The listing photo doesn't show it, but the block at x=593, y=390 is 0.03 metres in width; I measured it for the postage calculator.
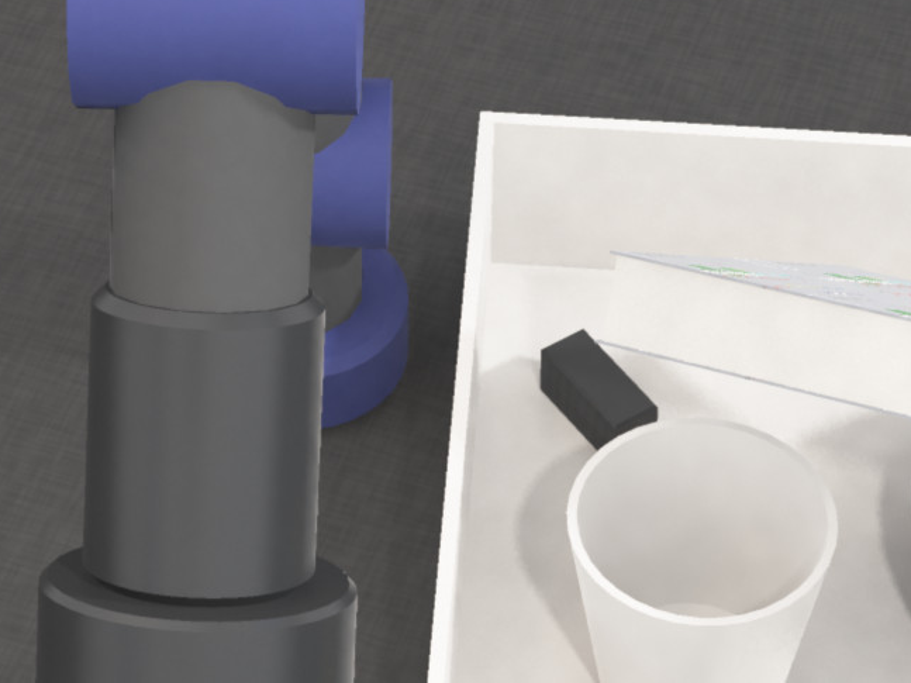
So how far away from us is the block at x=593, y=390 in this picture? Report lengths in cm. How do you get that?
Physical size ~ 3.0 cm (as stated)
Endpoints: (566, 415), (619, 367)
Apparent size = sqrt((619 - 566)**2 + (415 - 367)**2) = 72 px
Focal length ~ 4690 px
Depth = focal length * physical size / apparent size = 4690 * 3.0 / 72 = 195.4 cm
